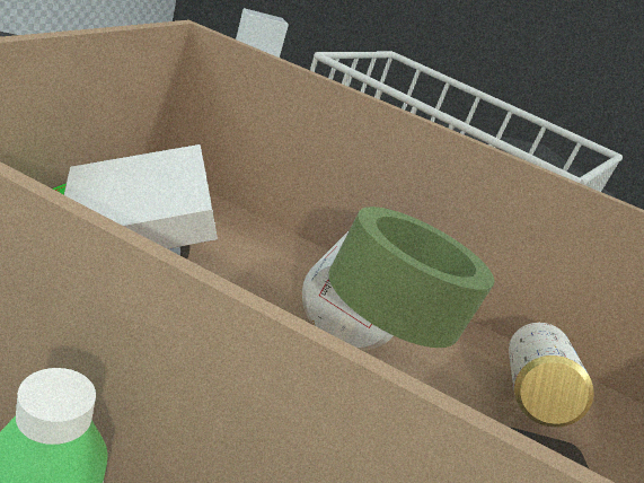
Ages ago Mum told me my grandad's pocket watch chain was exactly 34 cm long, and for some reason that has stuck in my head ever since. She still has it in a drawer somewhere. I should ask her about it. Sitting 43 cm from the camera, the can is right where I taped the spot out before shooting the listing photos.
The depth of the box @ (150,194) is 43 cm.
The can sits 43 cm from the camera.
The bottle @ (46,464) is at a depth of 24 cm.
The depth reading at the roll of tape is 37 cm.
